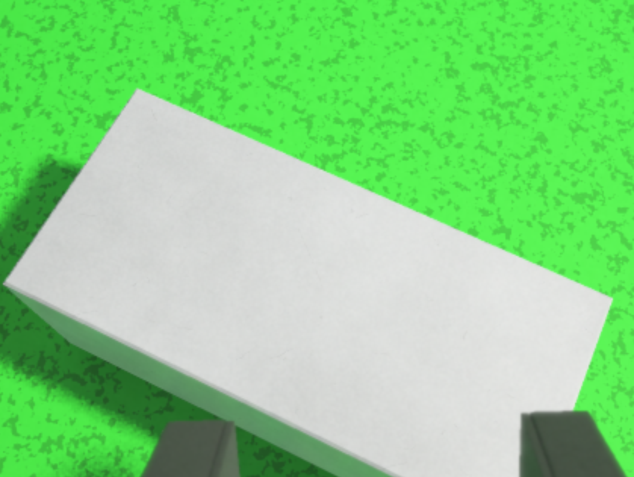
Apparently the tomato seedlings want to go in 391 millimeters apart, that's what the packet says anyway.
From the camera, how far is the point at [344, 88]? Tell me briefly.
297 millimeters or so.
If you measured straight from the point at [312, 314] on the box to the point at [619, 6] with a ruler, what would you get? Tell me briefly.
Around 192 millimeters, point to point.
